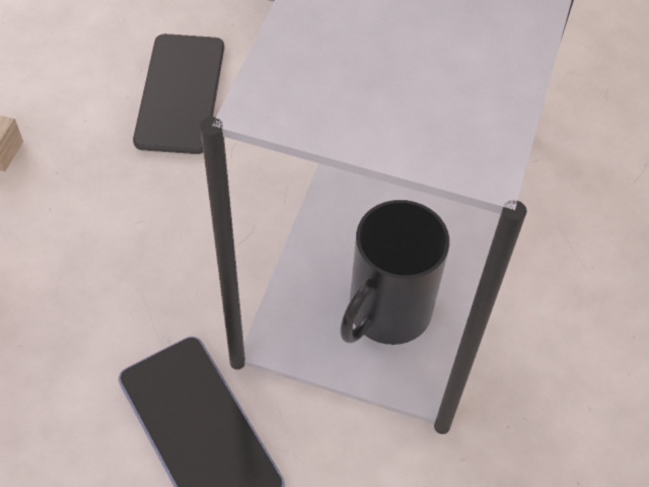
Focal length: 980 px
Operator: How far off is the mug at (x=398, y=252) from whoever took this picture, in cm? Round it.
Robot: 85 centimeters, roughly.
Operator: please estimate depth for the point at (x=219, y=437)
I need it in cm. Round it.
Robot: 80 centimeters.
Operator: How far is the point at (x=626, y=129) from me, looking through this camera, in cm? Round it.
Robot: 99 centimeters.
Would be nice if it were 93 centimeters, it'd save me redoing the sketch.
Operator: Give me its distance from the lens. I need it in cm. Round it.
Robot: The depth is 99 centimeters.
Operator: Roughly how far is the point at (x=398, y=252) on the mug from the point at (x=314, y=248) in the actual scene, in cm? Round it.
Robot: 9 centimeters
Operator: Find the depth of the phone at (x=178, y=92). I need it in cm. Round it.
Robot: Approximately 99 centimeters.
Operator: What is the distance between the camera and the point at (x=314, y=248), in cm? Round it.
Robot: Maybe 90 centimeters.
